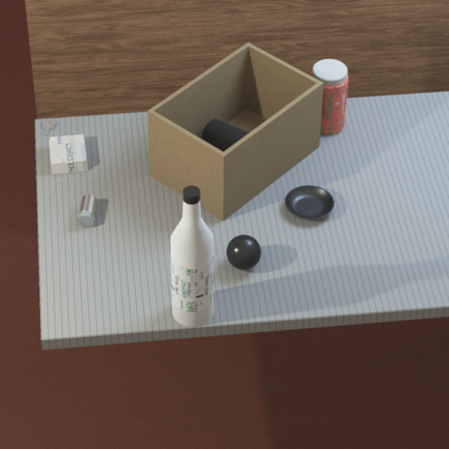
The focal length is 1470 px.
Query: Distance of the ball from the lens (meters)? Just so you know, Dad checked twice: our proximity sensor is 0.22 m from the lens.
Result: Approximately 2.73 m.
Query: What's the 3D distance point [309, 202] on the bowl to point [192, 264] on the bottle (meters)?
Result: Straight line: 0.43 m.
